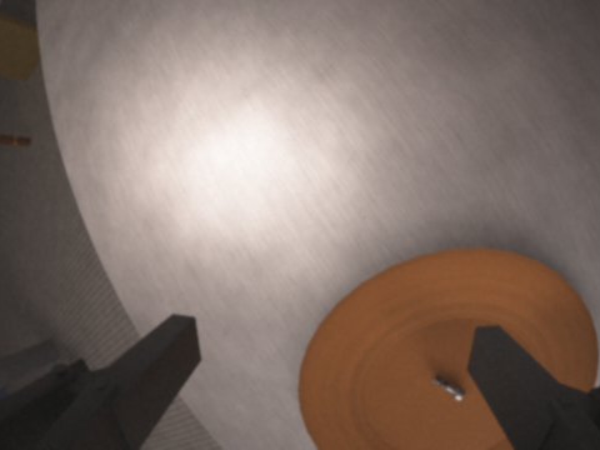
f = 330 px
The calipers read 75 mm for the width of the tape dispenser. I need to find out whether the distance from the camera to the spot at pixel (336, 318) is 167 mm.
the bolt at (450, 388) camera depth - 201 mm
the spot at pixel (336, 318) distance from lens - 220 mm
